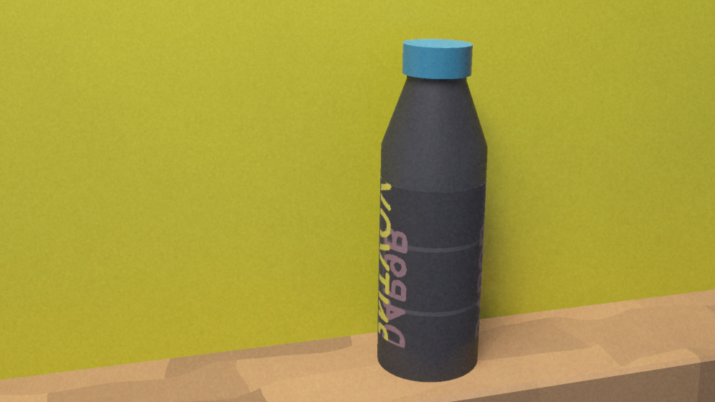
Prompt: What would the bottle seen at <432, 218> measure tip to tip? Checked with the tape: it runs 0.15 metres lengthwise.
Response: 0.15 metres

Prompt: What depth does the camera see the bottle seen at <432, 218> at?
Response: 0.355 metres

